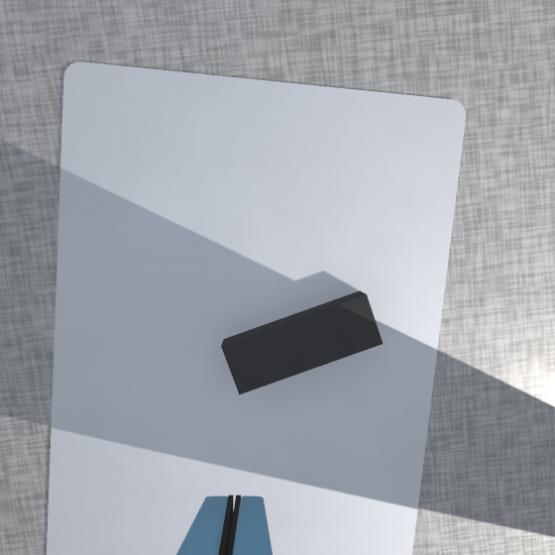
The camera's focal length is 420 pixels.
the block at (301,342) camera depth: 26.7 centimetres
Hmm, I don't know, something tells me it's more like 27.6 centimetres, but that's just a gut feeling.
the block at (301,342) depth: 26.7 centimetres
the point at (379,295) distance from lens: 28.6 centimetres
